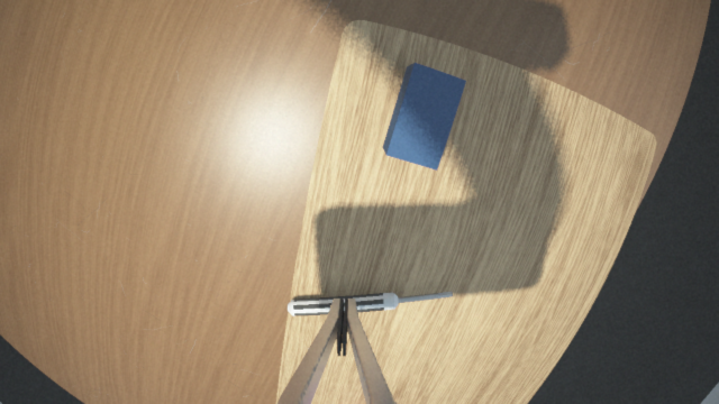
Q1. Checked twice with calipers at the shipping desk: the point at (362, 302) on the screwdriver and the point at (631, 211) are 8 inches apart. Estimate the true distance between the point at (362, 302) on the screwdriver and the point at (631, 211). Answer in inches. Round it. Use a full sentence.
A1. The point at (362, 302) on the screwdriver and the point at (631, 211) are 8 inches apart.

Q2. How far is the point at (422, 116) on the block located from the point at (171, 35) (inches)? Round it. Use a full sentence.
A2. The 3D distance between the point at (422, 116) on the block and the point at (171, 35) comes to 6 inches.

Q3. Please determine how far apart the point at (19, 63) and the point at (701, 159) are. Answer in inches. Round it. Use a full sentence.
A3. The point at (19, 63) and the point at (701, 159) are 71 inches apart.

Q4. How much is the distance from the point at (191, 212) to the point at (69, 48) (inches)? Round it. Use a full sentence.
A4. From the point at (191, 212) to the point at (69, 48) it is 6 inches.

